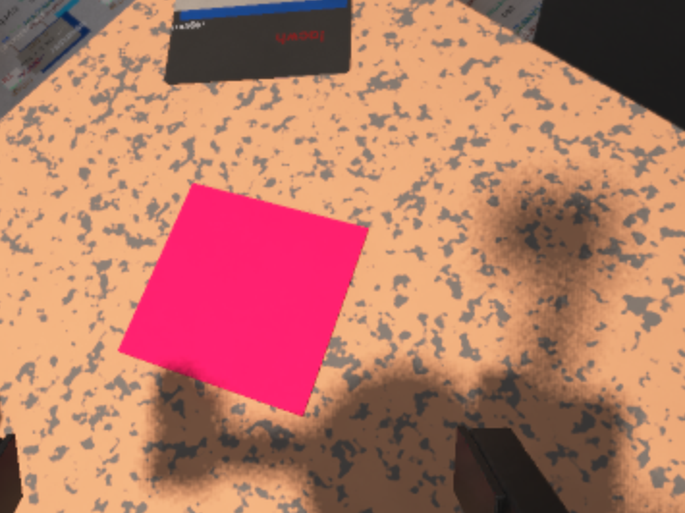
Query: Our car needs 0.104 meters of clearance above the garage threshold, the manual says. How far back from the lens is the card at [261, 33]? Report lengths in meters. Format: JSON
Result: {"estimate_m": 0.332}
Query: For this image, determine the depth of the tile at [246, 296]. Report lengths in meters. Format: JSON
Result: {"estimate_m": 0.28}
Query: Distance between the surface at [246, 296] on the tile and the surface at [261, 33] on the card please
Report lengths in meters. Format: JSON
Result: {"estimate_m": 0.13}
